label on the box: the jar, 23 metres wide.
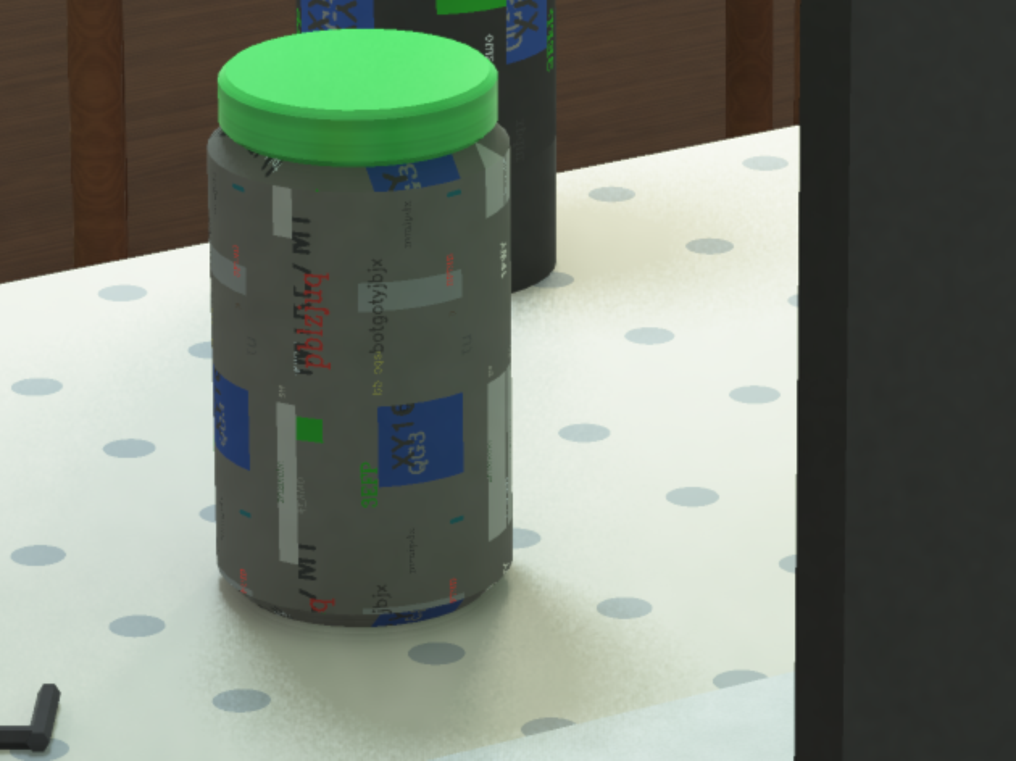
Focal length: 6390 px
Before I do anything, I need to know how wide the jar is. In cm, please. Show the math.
23 metres can't be right, so I'll go by the picture.
Depth ≈ 162.5 cm
Opposite edges: (211, 331), (511, 324)
Size in the image = √((511 − 211)² + (331 − 324)²) = 300 px
Actual size = depth × size in the image ÷ focal length = 162.5 × 300 ÷ 6390 = 7.6 cm
